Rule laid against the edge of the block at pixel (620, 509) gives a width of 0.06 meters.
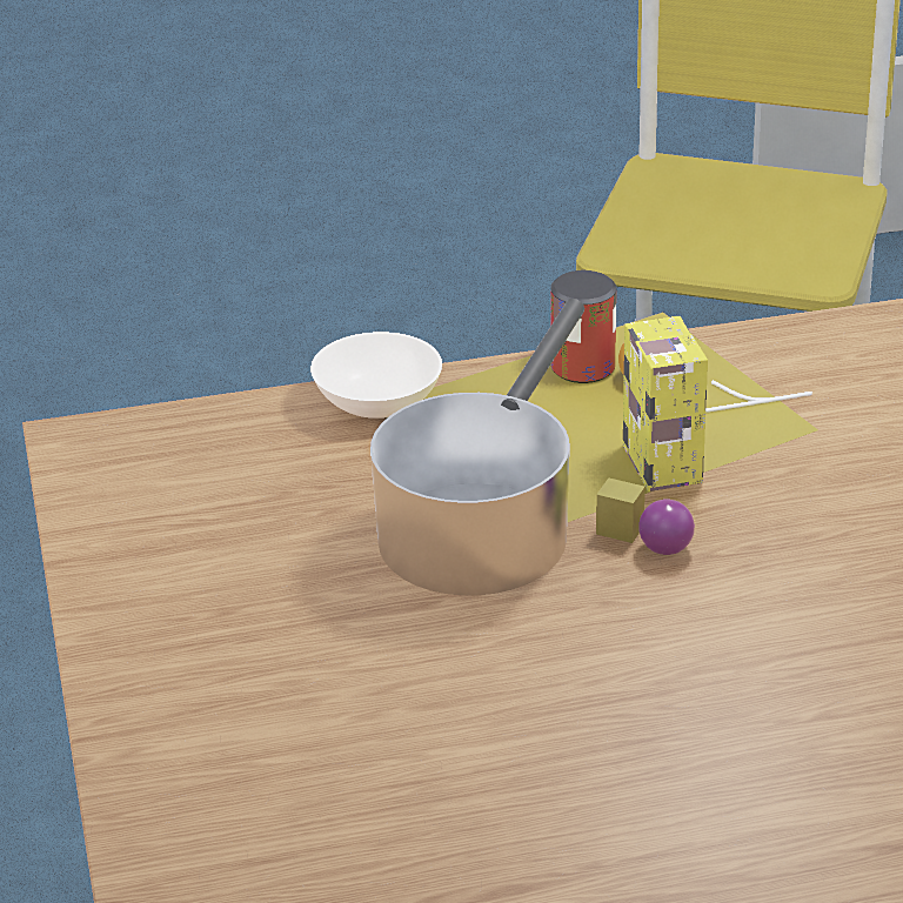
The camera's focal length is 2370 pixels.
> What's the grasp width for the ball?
0.07 meters
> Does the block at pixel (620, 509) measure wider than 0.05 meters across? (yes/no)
Yes
